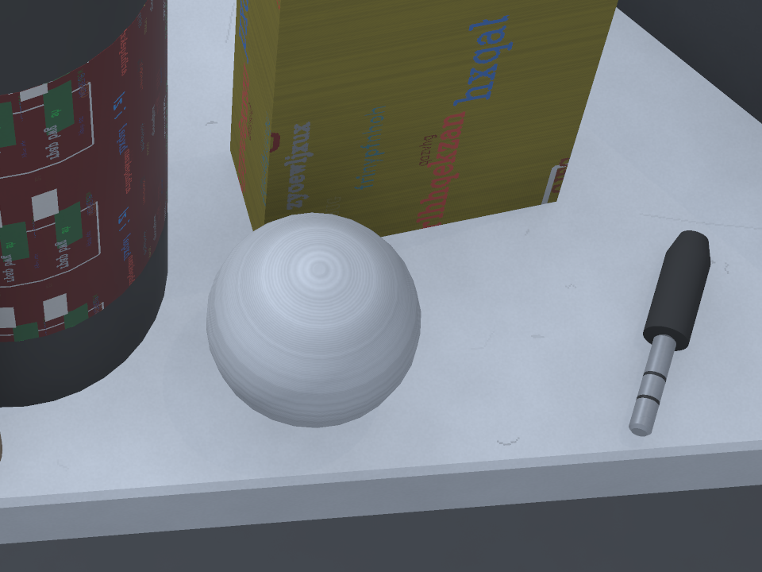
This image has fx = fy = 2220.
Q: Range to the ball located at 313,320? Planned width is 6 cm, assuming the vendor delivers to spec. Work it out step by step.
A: True size ≈ 5.5 cm
Edges: (207, 312), (419, 328)
Size in the image = √((419 − 207)² + (328 − 312)²) = 213 px
Depth = focal length × true size ÷ size in the image = 2220 × 5.5 ÷ 213 = 57.3 cm
